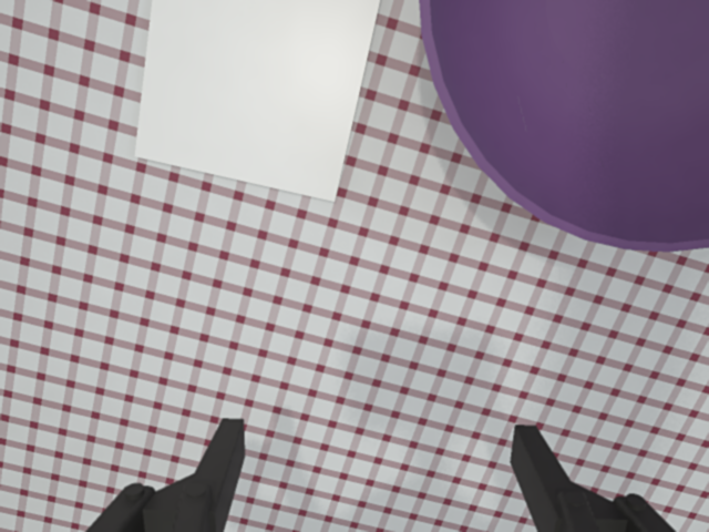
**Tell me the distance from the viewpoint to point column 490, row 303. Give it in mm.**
244

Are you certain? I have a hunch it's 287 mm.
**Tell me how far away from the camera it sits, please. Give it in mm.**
244

